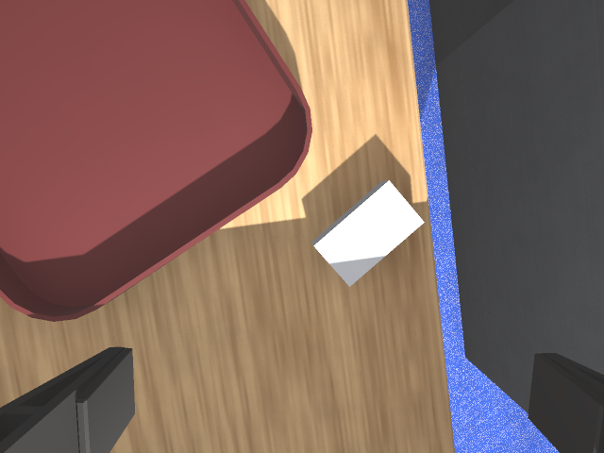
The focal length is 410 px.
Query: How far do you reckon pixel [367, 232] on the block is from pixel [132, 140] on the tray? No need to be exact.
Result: 16 centimeters
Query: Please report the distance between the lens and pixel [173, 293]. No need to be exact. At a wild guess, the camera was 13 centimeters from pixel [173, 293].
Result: 27 centimeters
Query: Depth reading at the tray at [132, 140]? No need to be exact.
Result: 26 centimeters
